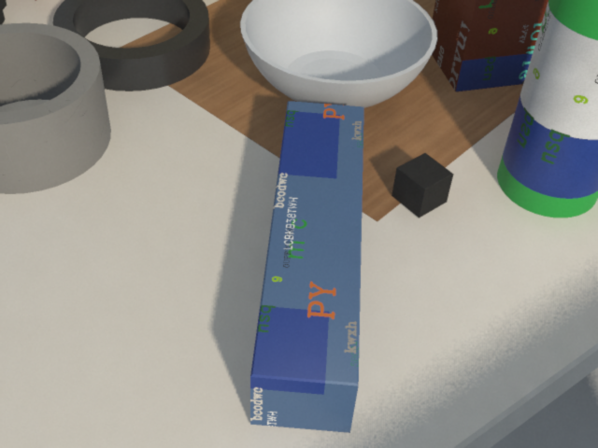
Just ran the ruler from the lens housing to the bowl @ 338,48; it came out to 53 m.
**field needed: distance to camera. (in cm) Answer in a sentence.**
53 m can't be right. It looks like about 53.1 cm.

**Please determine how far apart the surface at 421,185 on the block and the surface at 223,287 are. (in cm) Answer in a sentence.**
That's roughly 11.8 cm.

